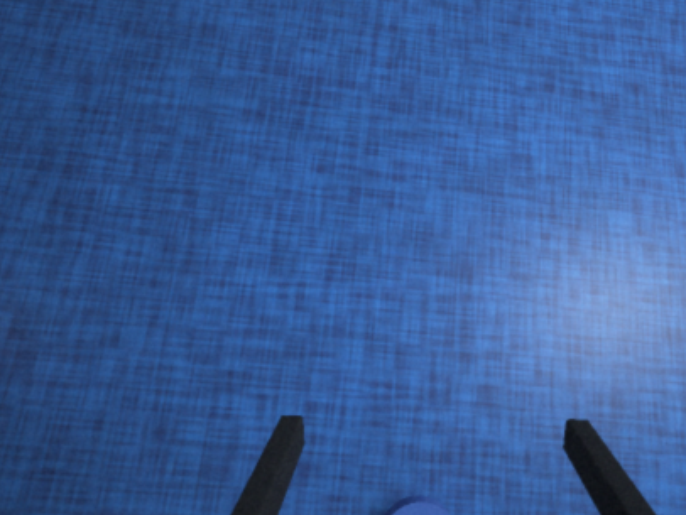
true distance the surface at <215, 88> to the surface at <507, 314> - 341 mm.
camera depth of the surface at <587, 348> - 351 mm.
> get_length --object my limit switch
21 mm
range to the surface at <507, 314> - 362 mm.
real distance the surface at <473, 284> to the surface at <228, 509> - 265 mm.
